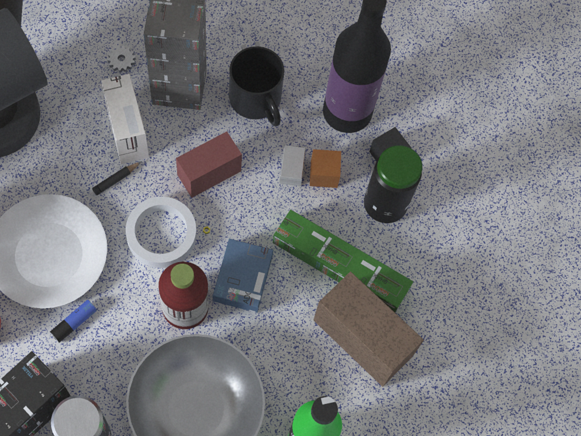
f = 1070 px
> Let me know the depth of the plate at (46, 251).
I'd estimate 155 cm.
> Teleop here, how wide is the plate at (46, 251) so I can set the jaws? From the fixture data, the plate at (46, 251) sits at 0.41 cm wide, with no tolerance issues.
Roughly 17 cm. The 0.41 cm figure must have the wrong number or unit.
